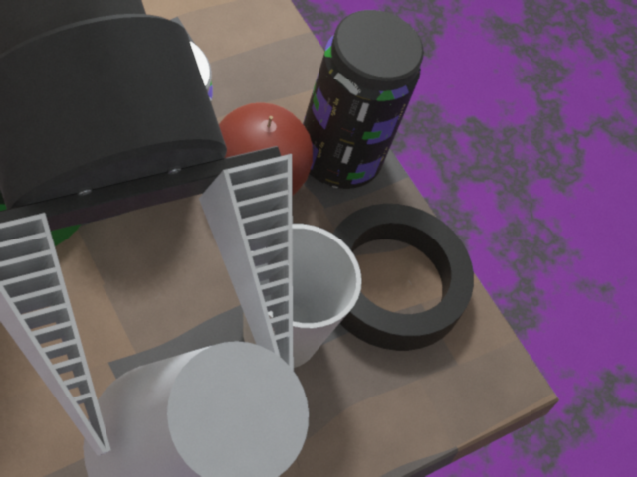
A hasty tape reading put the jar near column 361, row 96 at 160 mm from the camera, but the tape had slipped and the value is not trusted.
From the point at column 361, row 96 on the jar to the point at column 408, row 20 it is 1232 mm.
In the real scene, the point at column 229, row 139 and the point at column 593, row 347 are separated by 1037 mm, point to point.
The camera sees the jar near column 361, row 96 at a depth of 818 mm.
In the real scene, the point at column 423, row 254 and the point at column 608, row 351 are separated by 926 mm, point to point.
